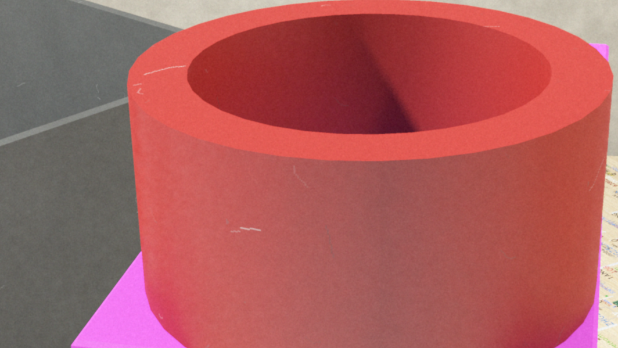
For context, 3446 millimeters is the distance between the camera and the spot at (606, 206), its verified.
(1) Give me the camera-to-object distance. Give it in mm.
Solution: 3446 millimeters
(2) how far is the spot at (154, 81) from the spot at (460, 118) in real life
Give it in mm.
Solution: about 100 millimeters
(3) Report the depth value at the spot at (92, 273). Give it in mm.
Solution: about 726 millimeters
